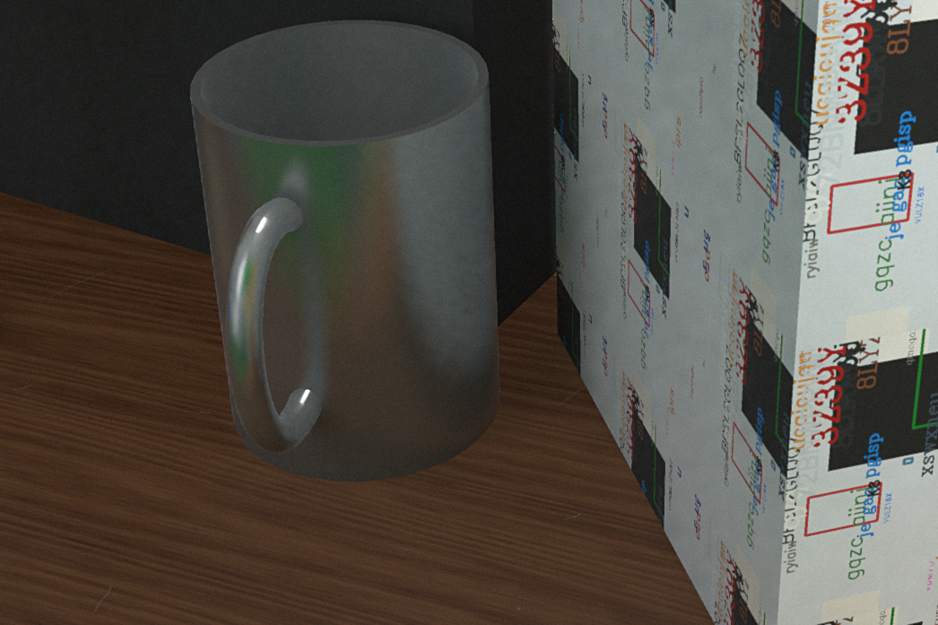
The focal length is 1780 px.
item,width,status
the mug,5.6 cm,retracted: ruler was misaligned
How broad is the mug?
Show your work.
Distance ≈ 52.3 cm
Endpoints: (212, 259), (494, 242)
Apparent size = √((494 - 212)² + (259 - 242)²) = 283 px
Physical size = distance · apparent size / focal length = 52.3 · 283 / 1780 = 8.3 cm
